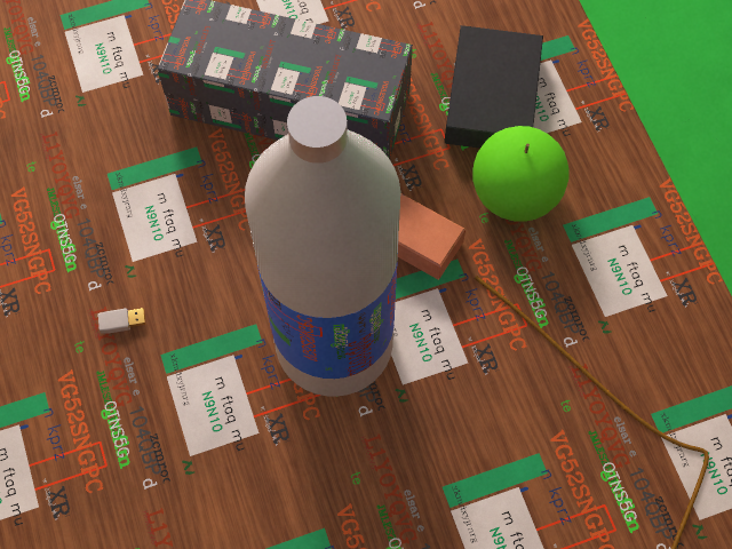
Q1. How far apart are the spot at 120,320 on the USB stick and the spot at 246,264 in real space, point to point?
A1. Roughly 10 cm

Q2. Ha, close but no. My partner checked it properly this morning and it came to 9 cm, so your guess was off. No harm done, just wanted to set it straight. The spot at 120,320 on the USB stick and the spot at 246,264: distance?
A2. 9 cm

